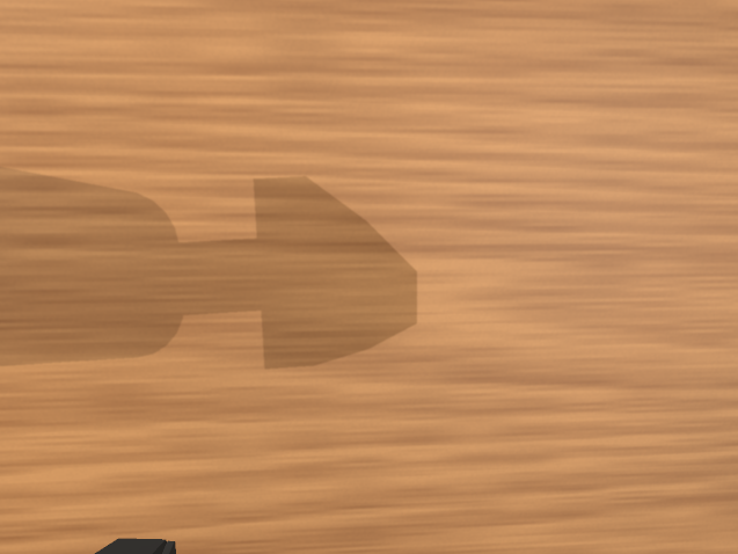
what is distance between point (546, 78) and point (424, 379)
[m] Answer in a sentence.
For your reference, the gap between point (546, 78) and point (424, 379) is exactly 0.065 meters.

A straight line from point (546, 78) to point (424, 379) would be 0.065 meters long.

